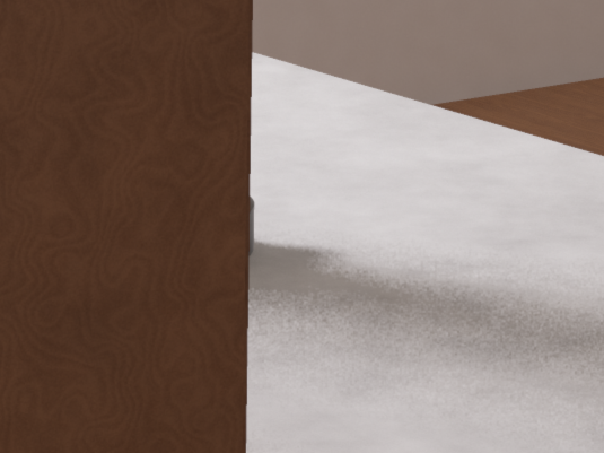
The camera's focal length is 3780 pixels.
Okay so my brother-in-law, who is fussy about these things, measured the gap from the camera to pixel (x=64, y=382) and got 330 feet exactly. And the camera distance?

It looks closer to 5.3 feet, so I'd double-check that 330 feet.

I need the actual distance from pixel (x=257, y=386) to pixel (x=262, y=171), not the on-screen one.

approx 1.3 feet

